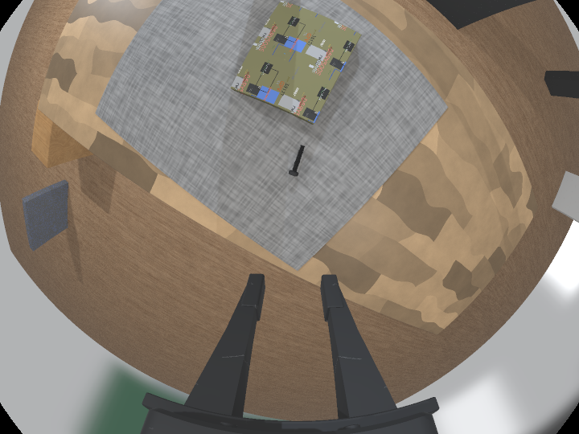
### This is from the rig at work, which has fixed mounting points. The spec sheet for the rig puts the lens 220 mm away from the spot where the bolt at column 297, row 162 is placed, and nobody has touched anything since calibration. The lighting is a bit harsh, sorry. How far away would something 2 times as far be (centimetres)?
44 centimeters.

